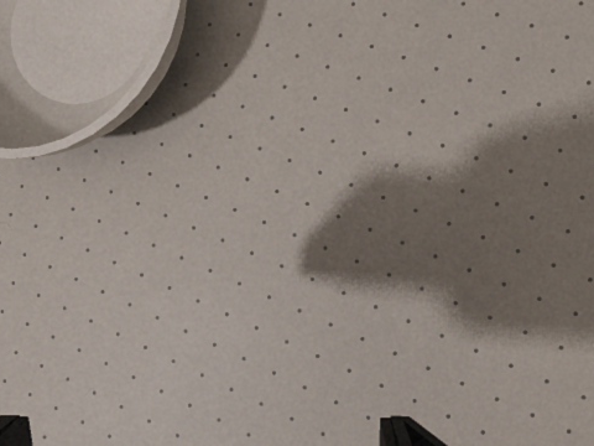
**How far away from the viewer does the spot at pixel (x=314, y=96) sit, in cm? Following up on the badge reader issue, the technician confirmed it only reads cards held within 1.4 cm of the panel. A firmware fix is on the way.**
17.4 cm

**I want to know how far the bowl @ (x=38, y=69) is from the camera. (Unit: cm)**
19 cm

